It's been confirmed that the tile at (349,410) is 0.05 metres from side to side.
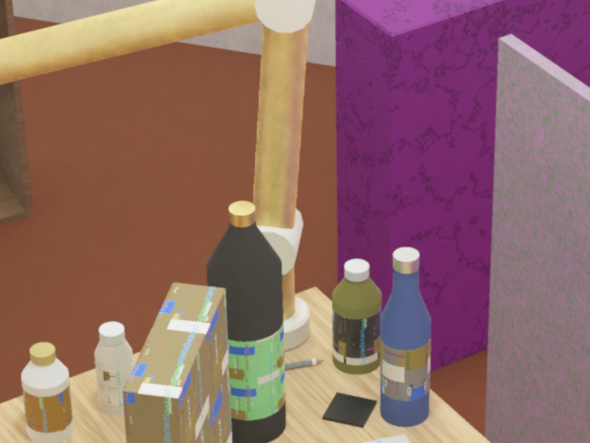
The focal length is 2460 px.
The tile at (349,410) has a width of 0.05 metres.
